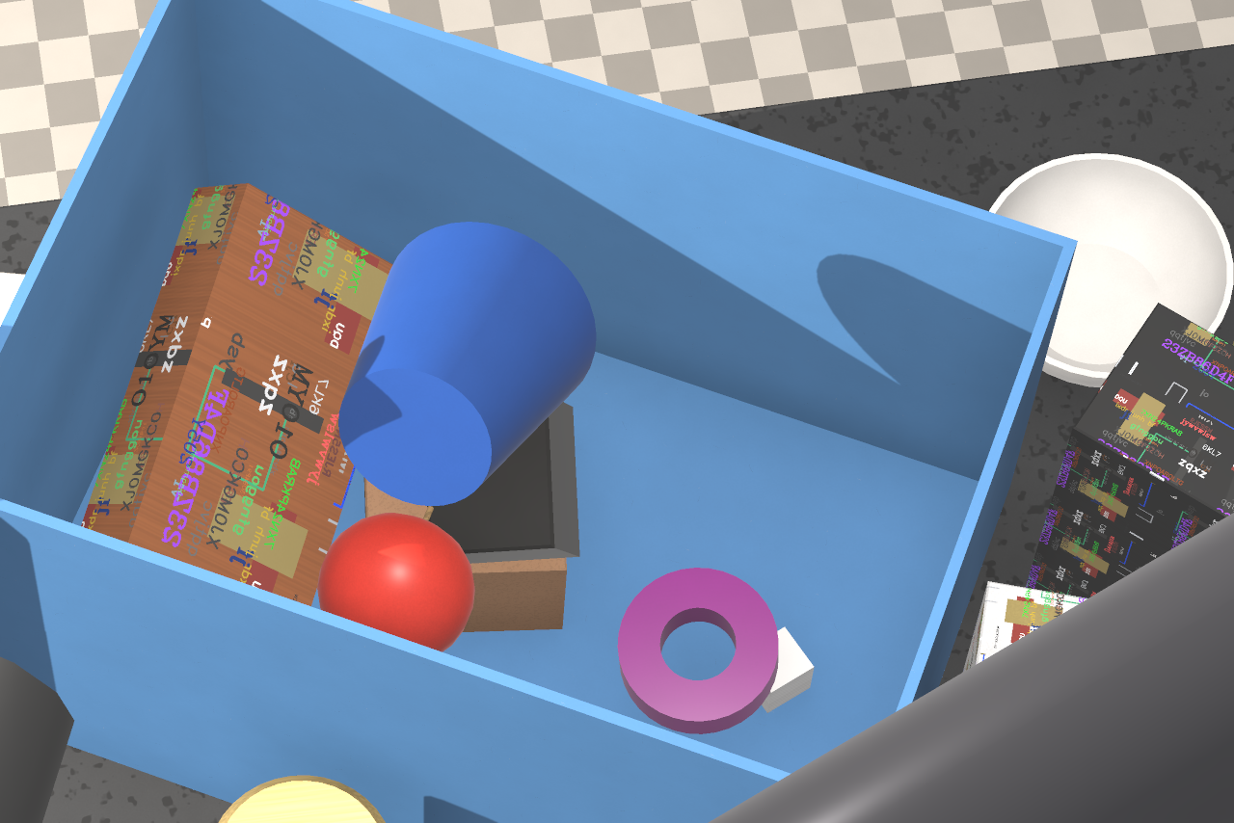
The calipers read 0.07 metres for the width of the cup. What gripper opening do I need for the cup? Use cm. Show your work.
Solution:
Actual size = 7.0 cm (given)
Answer: 7.0 cm
